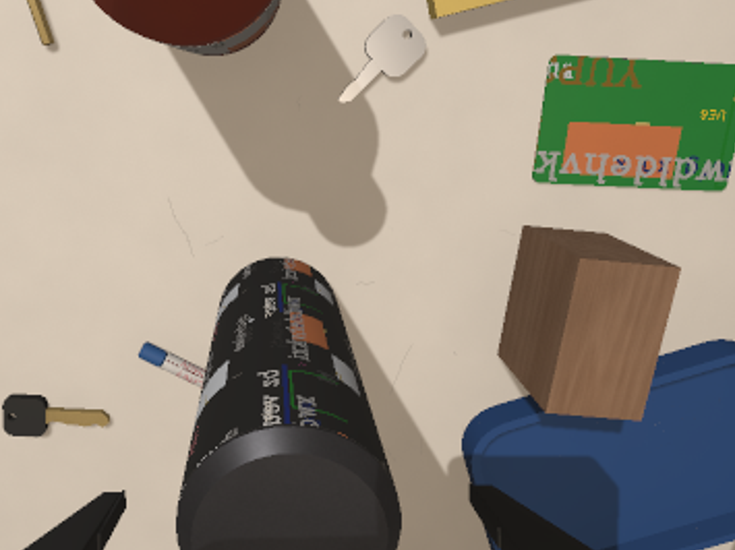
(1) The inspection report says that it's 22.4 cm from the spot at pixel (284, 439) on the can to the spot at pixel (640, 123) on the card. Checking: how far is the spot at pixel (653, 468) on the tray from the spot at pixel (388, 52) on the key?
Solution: About 25.2 cm
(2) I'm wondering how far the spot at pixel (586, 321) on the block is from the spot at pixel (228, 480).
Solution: About 16.2 cm
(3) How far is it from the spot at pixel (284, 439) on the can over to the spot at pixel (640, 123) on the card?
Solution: 22.4 cm
